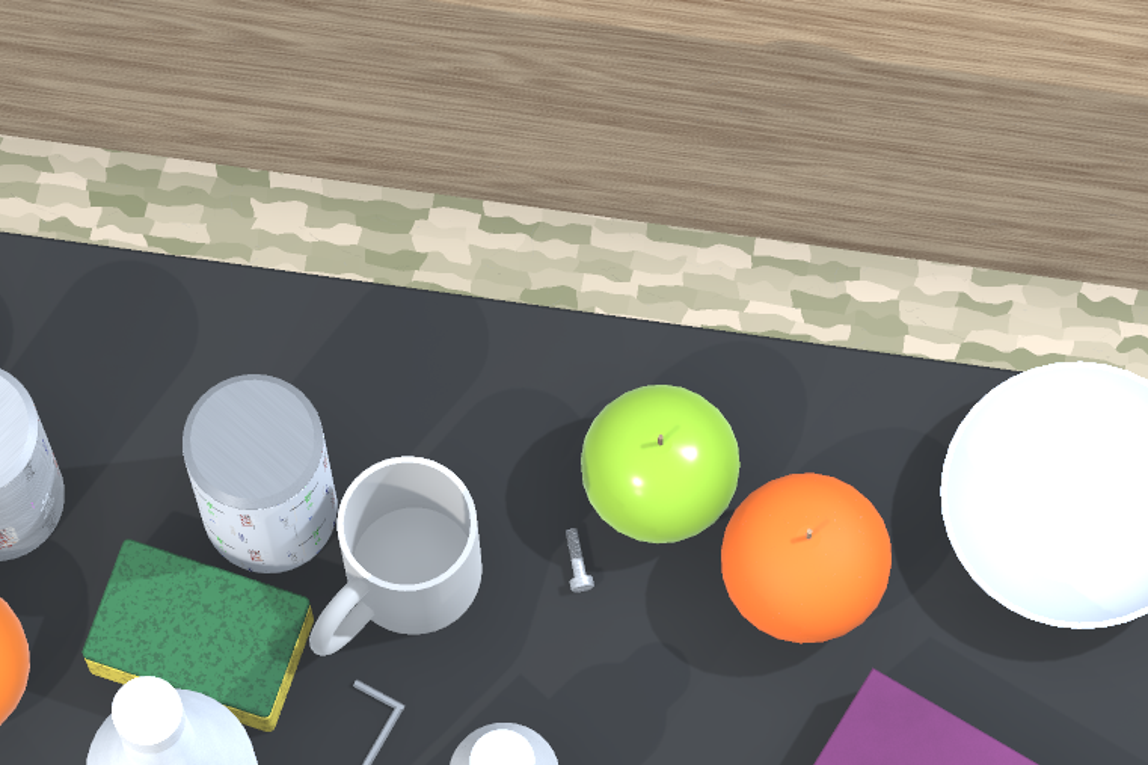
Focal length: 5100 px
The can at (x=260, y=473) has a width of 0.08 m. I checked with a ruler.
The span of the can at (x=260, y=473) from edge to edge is 0.08 m.
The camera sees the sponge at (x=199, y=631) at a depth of 3.06 m.
